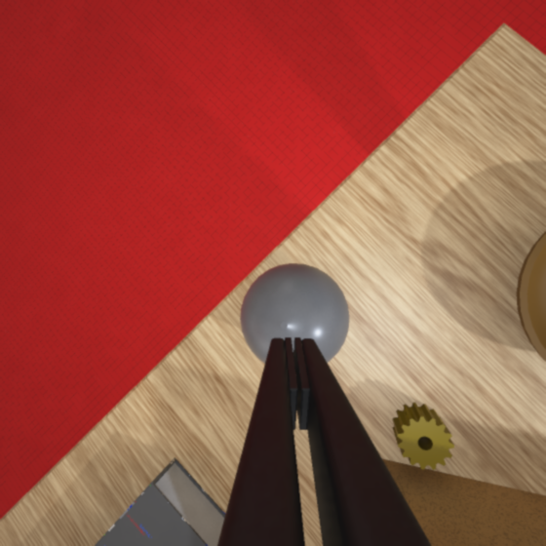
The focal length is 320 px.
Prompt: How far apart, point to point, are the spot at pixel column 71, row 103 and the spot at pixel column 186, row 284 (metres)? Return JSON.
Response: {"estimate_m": 0.837}

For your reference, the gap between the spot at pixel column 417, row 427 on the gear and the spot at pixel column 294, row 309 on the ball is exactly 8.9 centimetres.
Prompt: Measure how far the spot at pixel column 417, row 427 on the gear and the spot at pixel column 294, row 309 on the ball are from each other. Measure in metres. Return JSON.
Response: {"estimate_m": 0.089}

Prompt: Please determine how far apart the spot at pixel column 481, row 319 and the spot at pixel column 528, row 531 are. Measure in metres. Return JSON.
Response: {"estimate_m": 0.091}

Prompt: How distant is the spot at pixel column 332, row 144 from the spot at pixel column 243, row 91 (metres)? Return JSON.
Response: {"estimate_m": 0.345}

